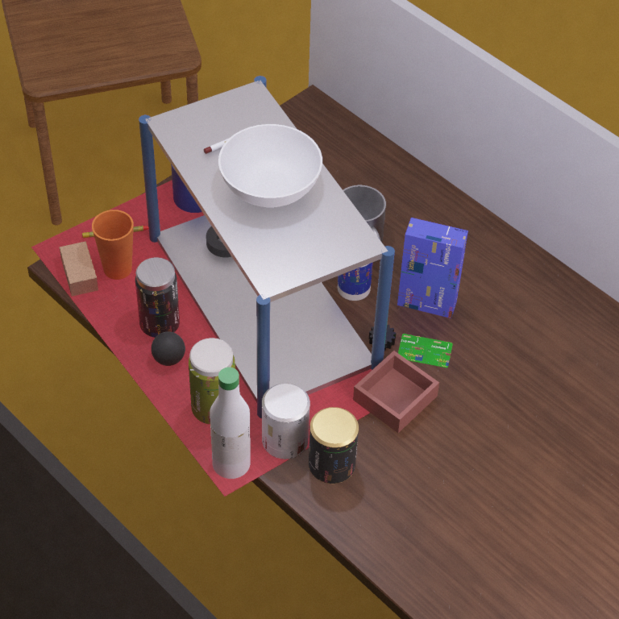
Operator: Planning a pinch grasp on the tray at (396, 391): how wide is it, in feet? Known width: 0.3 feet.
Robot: 0.3
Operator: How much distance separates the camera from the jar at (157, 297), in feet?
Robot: 6.9
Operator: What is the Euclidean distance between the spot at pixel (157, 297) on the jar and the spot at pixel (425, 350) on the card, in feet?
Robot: 1.3
